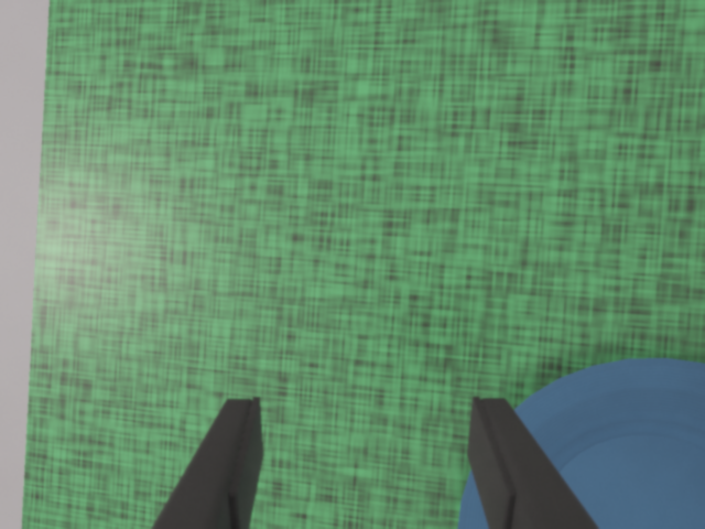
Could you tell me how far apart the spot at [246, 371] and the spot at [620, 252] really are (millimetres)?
As the crow flies, the spot at [246, 371] to the spot at [620, 252] is 176 mm.
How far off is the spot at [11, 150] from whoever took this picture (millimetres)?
The camera is separated from the spot at [11, 150] by 1092 mm.
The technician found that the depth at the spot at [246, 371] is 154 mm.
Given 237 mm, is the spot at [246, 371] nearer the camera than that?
yes
